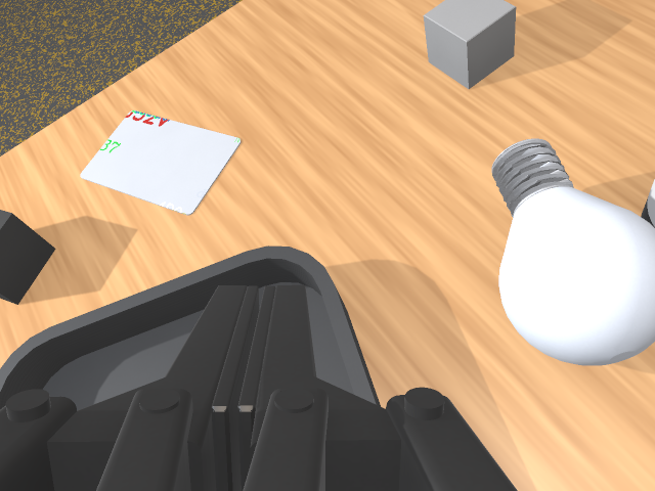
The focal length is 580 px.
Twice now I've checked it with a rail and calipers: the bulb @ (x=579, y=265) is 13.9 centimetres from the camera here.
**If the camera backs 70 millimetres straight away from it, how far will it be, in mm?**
209 millimetres

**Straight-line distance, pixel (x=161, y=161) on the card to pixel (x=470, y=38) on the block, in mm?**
136 millimetres

